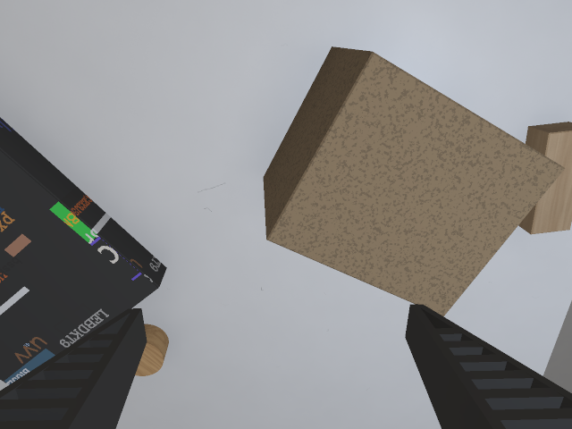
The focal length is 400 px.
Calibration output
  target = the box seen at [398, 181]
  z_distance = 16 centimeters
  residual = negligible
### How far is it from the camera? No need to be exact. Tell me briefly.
In camera coordinates, the box seen at [398, 181] has a depth of 16 centimeters.

